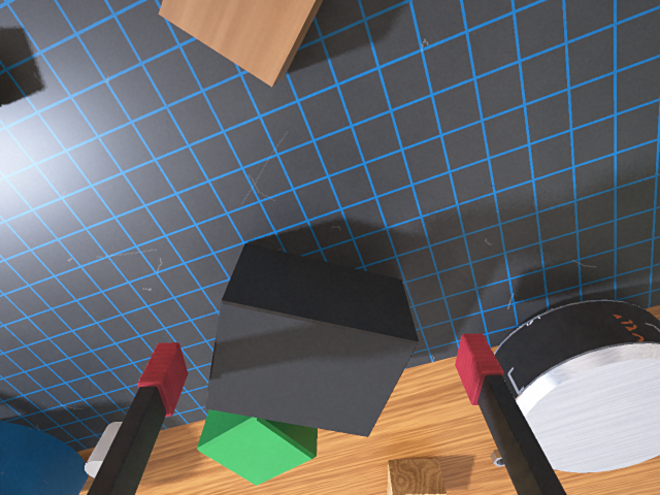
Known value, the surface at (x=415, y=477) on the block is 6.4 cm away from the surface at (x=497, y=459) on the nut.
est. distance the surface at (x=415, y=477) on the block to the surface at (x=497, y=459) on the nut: 6.4 cm
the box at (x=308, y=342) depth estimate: 16.4 cm
